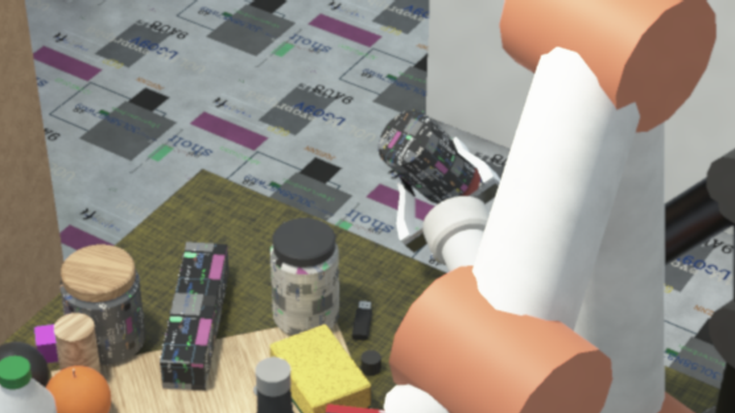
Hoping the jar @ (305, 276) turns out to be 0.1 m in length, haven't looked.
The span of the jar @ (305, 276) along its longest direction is 0.12 m.
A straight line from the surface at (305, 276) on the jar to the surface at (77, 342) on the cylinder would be 0.24 m long.
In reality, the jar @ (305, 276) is 0.07 m wide.
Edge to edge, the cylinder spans 0.04 m.
